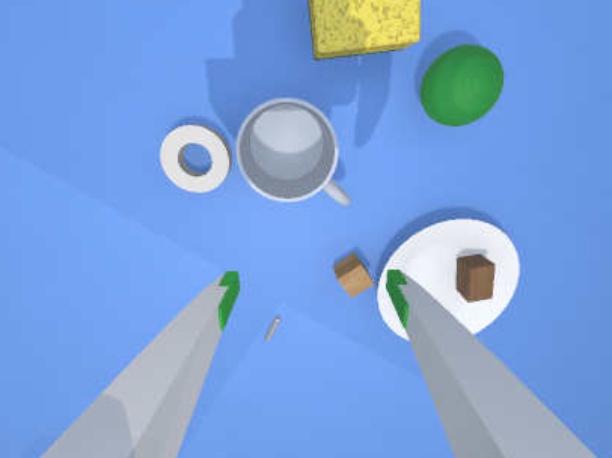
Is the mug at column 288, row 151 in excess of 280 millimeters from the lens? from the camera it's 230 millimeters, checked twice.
nope
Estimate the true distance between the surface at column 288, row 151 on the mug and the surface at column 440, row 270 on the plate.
Straight line: 180 millimeters.
